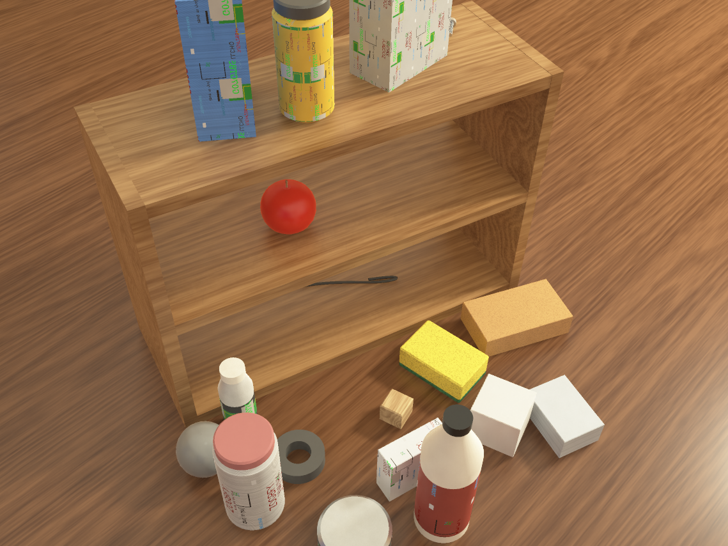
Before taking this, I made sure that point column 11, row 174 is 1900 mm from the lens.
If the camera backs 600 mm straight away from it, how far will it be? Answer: That would be 2500 mm.
